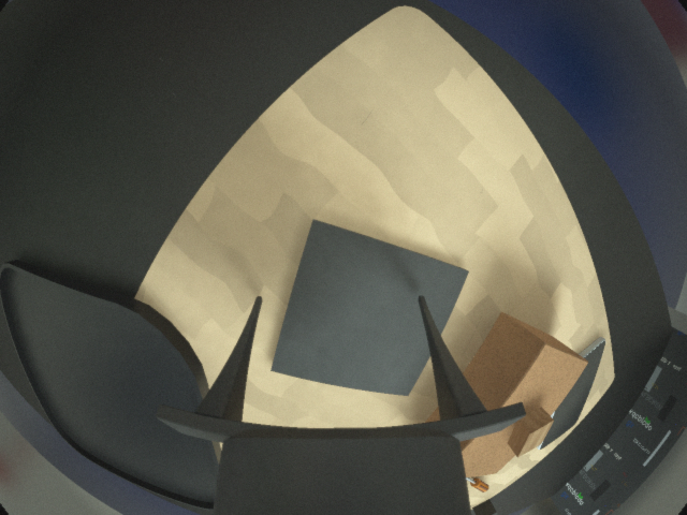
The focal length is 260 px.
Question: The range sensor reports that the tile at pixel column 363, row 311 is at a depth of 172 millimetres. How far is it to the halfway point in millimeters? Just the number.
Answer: 86

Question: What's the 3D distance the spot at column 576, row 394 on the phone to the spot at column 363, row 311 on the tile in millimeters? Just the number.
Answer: 373

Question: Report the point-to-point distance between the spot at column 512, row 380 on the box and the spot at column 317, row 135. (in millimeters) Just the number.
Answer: 216

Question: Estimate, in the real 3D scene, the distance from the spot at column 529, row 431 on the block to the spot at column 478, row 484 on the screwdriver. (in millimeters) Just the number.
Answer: 244

